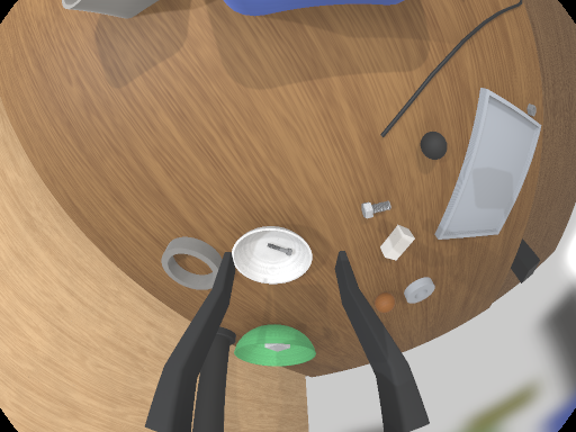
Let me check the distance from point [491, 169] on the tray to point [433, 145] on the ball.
0.168 m
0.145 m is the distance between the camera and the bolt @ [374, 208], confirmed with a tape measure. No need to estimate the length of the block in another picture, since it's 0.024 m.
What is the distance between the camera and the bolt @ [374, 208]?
0.145 m
